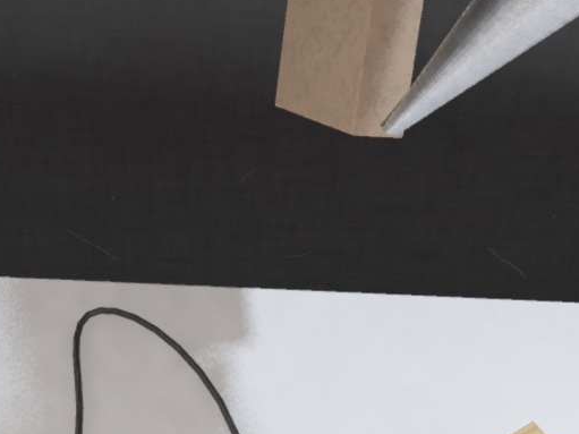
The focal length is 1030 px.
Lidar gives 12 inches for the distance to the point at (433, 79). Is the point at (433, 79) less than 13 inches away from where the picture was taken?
Yes.

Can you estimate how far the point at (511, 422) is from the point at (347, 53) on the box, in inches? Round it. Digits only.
6

